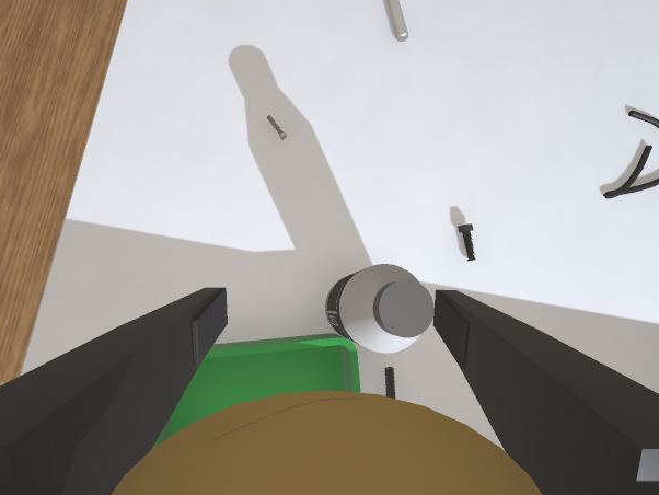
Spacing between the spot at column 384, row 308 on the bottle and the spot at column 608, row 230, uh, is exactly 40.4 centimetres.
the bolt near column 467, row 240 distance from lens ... 46.1 centimetres.
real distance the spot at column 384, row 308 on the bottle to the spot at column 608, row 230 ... 40.4 centimetres.
